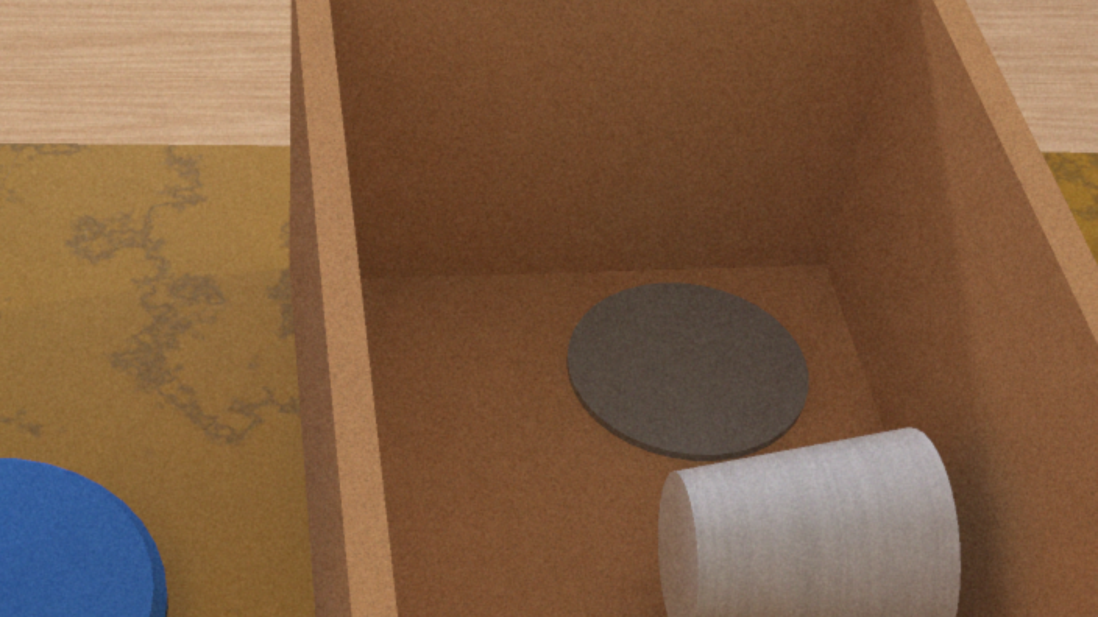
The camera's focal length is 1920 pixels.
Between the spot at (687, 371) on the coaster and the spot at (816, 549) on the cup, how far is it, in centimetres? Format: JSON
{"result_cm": 16.9}
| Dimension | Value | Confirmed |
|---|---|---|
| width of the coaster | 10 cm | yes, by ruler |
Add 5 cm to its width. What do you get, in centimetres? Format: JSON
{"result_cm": 15}
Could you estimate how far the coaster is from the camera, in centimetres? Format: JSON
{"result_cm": 80.1}
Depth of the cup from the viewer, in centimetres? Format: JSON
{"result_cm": 65.1}
